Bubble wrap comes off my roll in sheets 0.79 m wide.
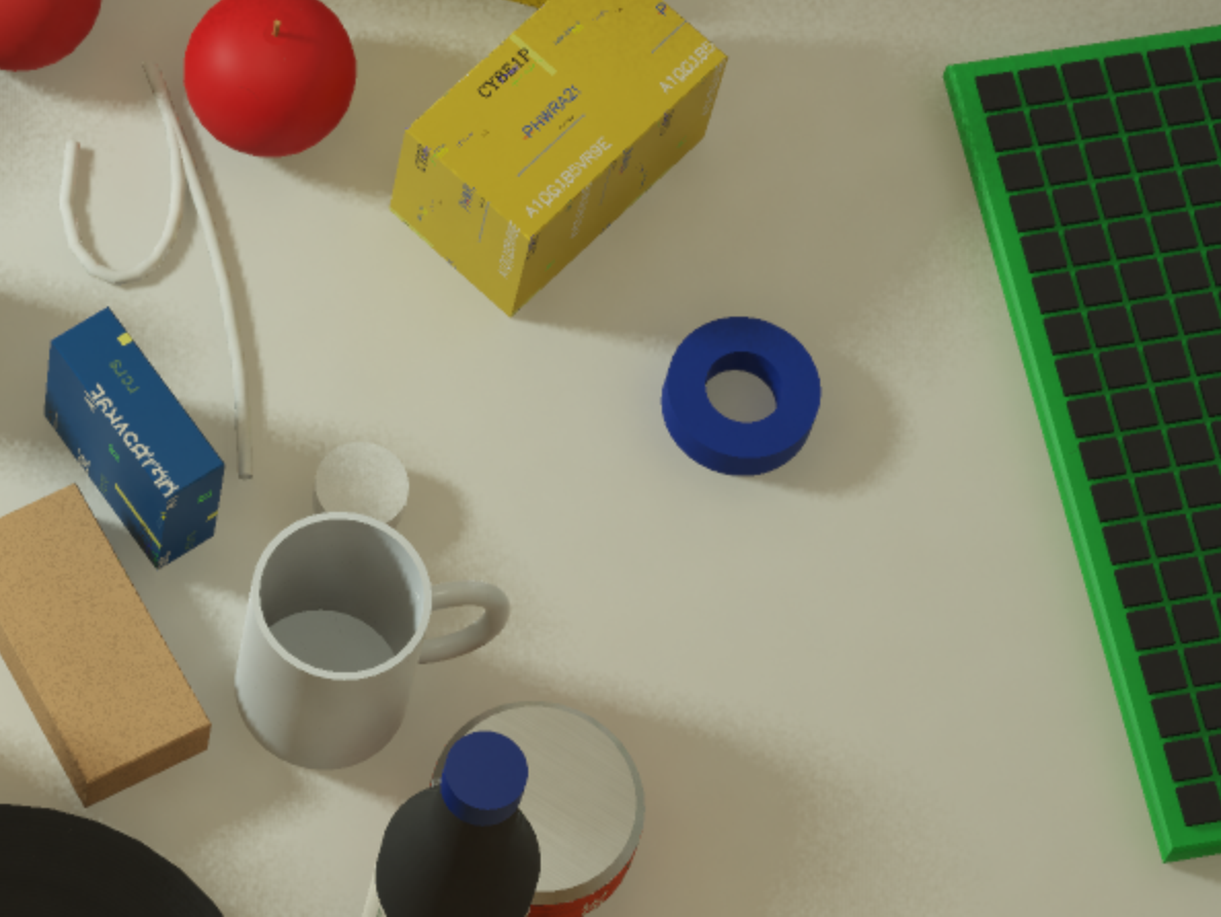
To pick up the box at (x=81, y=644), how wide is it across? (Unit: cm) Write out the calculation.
Depth ≈ 235.3 cm
Edge pixels: (14, 680), (144, 609)
Size in pixels = √((144 - 14)² + (680 - 609)²) = 148 px
Focal length ≈ 5930 px
True size = depth × size in pixels / focal length = 235.3 × 148 / 5930 = 5.9 cm
